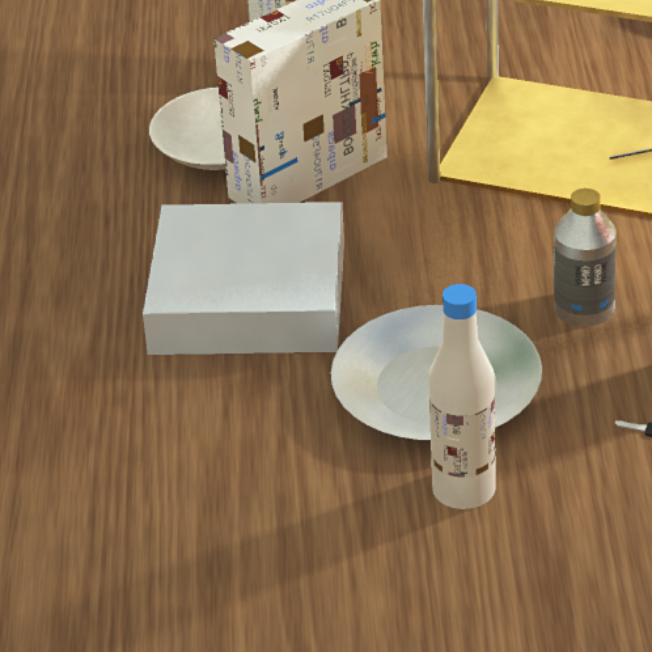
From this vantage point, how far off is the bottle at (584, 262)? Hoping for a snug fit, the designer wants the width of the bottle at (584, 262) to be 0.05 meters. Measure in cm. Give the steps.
Actual span: about 6.1 cm
Edge pixels: (554, 257), (614, 257)
Span in the image = 614 - 554 = 60 px
Focal length: about 2320 px
Depth = focal length * actual span / span in the image = 2320 * 6.1 / 60 = 235.9 cm
